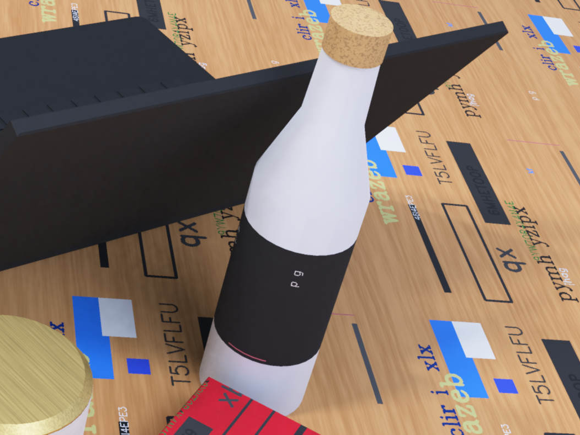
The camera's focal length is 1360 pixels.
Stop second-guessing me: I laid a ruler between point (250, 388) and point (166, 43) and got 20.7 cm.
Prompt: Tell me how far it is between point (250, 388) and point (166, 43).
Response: 20.7 cm

